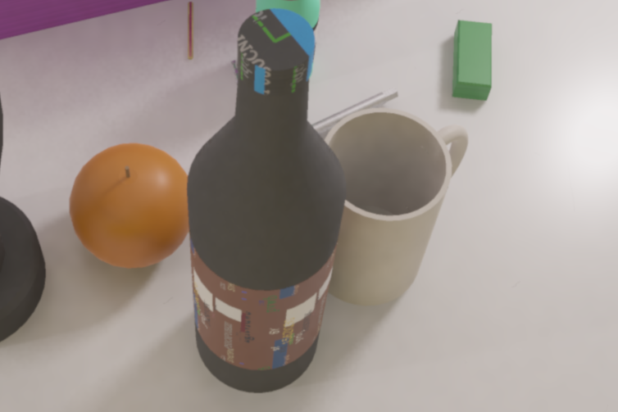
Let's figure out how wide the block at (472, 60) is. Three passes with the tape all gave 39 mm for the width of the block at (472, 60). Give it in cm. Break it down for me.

Physical span ≈ 3.9 cm (as stated)
So the width is 3.9 cm.
